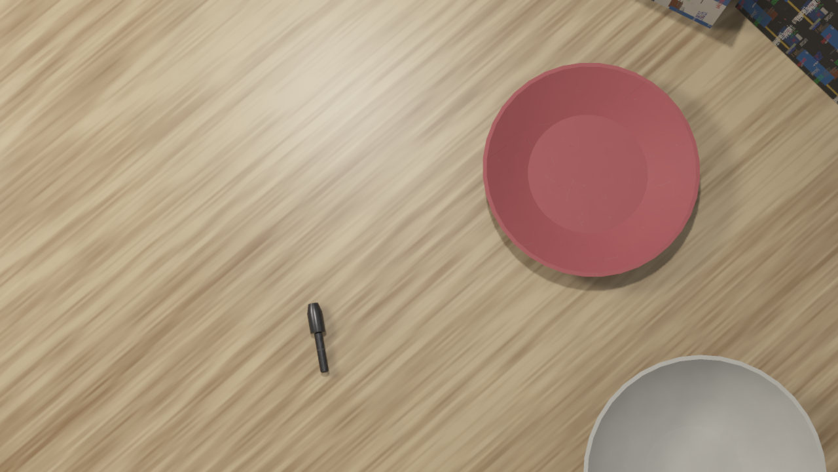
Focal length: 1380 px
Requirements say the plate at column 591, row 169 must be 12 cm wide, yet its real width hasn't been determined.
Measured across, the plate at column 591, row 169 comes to 16 cm.
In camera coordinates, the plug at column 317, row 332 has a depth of 102 cm.
